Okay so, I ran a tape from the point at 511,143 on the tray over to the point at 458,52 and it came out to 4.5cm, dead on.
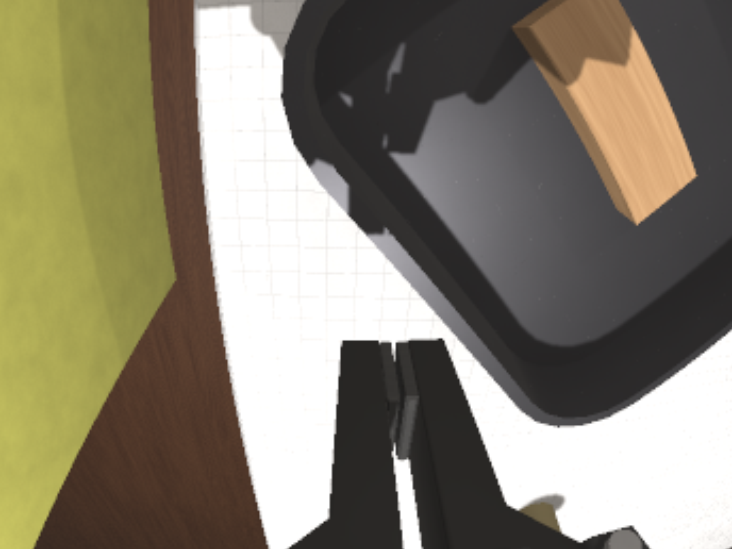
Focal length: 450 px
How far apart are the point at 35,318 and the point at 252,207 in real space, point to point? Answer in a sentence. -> Going straight from the point at 35,318 to the point at 252,207 covers 66.9cm.
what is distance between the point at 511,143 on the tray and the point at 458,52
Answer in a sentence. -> The 3D distance between the point at 511,143 on the tray and the point at 458,52 comes to 4.5cm.
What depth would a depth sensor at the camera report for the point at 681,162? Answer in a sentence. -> The z-distance from the camera to the point at 681,162 is 16.3cm.
